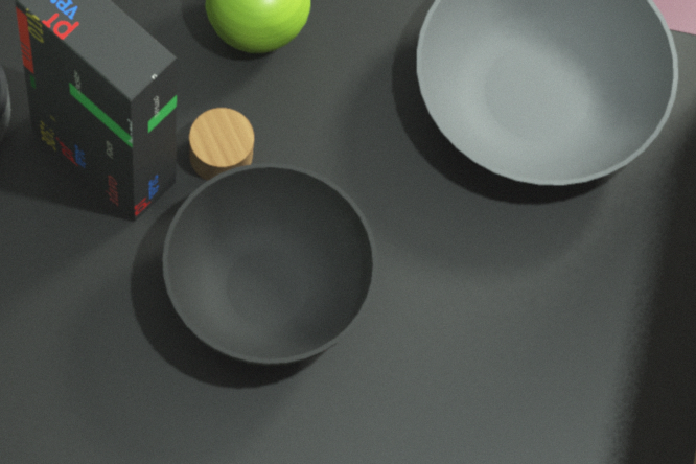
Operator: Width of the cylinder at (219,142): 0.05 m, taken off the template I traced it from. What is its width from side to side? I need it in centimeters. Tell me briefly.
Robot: Based on your figure, 5 centimeters.
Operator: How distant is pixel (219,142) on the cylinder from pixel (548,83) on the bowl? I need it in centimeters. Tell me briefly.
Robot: I get 26 centimeters.
